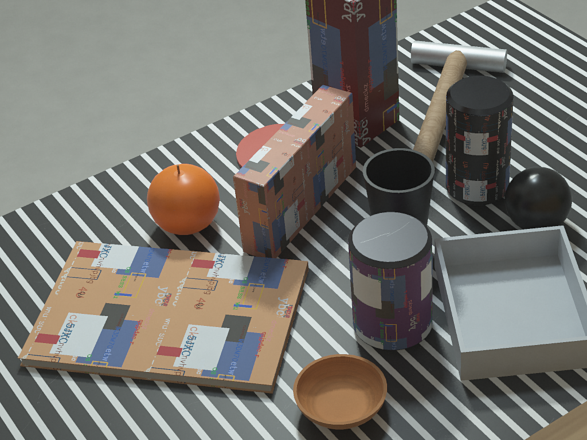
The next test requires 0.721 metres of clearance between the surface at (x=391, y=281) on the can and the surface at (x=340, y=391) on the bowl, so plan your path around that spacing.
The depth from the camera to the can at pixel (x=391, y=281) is 1.092 metres.
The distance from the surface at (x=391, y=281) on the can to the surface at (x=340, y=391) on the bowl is 0.11 metres.
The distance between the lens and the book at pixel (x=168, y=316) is 1.193 metres.
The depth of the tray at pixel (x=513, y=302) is 1.185 metres.
